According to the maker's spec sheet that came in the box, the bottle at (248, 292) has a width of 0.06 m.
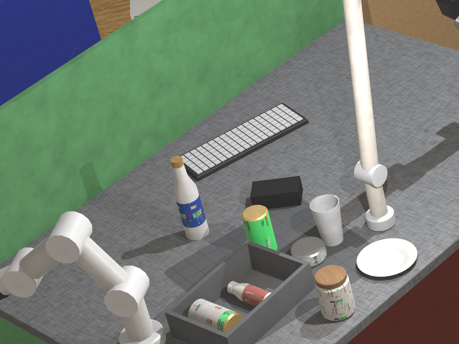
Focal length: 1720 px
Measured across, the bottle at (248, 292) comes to 0.06 m.
